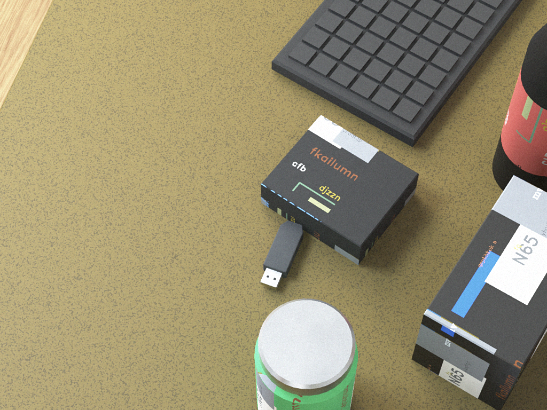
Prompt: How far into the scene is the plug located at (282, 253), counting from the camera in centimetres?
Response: 78.8 centimetres

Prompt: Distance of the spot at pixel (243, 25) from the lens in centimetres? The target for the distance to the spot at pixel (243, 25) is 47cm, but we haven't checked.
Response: 90.4 centimetres

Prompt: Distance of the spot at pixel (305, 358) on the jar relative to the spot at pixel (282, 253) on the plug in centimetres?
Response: 15.3 centimetres

